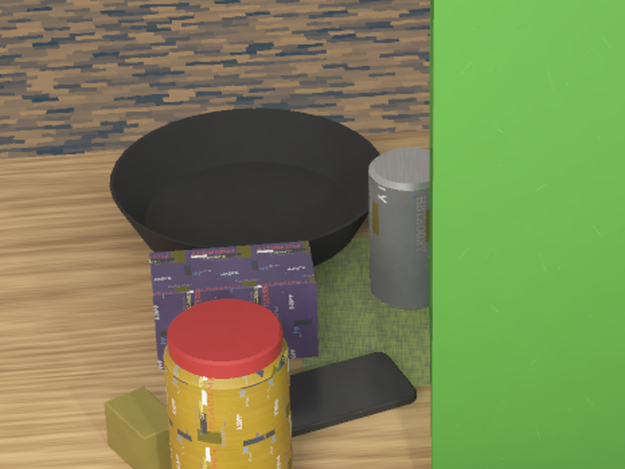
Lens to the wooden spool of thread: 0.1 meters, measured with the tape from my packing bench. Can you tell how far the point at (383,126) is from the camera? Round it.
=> 3.6 meters.
